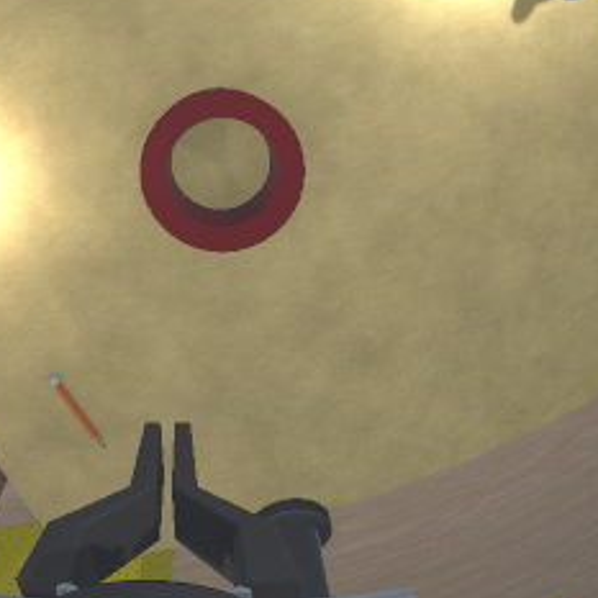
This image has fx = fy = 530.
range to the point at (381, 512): 187.4 cm
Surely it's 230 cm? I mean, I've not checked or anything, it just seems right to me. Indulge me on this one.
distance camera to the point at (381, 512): 187.4 cm
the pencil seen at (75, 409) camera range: 45.4 cm
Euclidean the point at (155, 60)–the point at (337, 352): 29.2 cm
